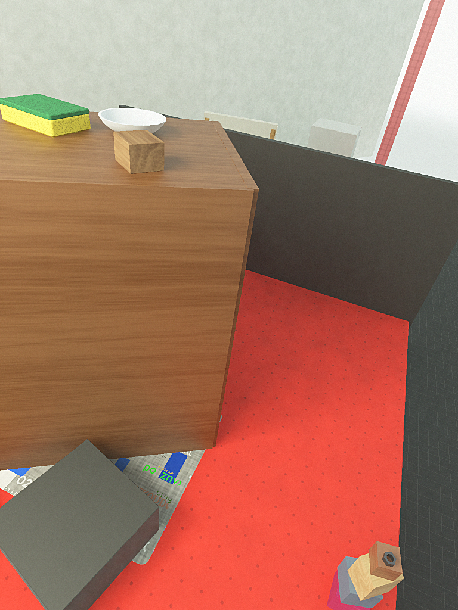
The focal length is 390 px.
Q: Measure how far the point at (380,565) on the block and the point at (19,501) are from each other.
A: 0.481 m
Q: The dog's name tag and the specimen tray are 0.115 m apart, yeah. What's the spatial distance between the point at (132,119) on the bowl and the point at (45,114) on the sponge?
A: 0.125 m
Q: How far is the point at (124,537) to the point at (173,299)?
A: 0.331 m
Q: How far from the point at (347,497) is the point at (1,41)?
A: 2.989 m
